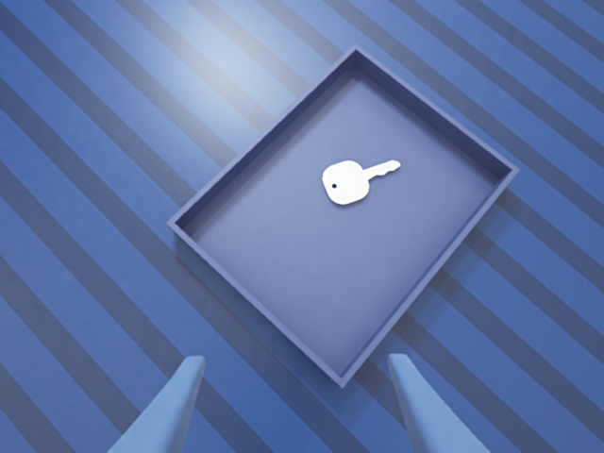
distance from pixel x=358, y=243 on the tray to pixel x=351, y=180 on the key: 0.04m
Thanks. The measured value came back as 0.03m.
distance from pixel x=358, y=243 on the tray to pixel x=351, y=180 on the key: 0.03m
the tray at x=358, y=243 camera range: 0.2m
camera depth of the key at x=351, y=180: 0.2m
